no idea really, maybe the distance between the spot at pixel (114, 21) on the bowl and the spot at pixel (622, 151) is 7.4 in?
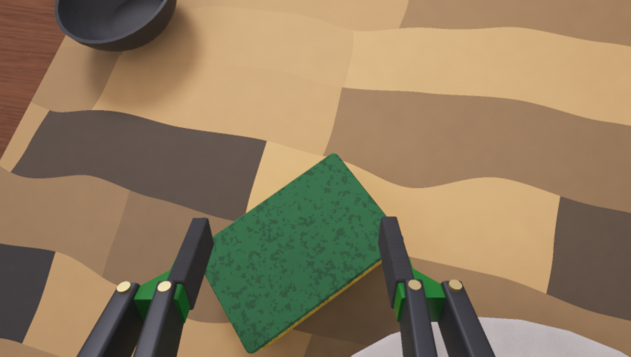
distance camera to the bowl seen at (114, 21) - 12.4 in
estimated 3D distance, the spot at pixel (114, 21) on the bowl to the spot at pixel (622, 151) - 15.5 in
